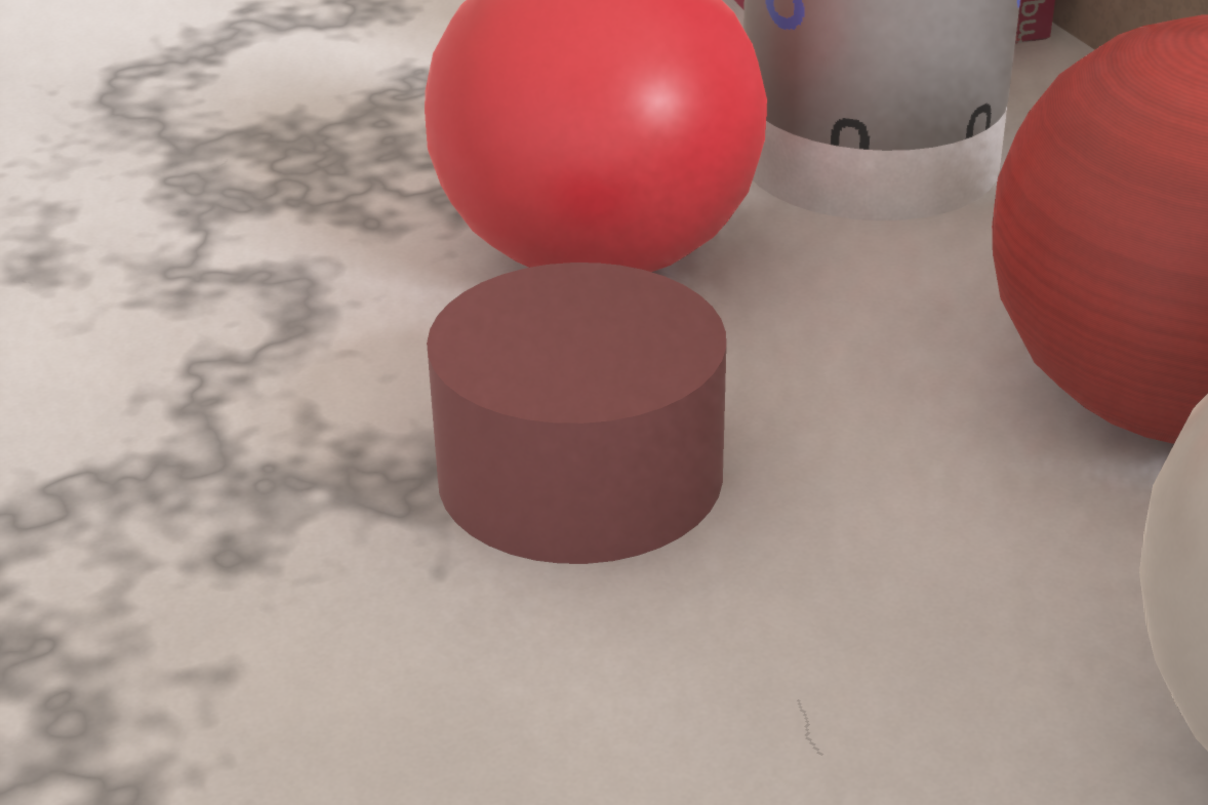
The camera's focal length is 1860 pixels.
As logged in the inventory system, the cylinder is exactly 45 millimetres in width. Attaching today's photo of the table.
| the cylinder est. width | 45 millimetres |
